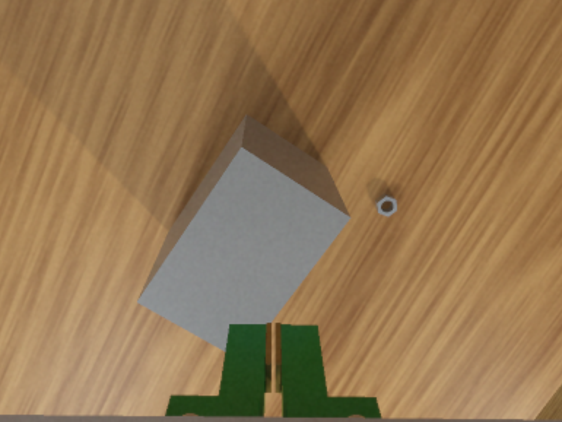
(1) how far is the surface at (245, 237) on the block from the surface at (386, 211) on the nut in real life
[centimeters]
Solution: around 9.7 centimeters
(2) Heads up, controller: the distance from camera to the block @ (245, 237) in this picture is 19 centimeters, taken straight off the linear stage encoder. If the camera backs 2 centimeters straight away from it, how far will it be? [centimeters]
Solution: 21 centimeters
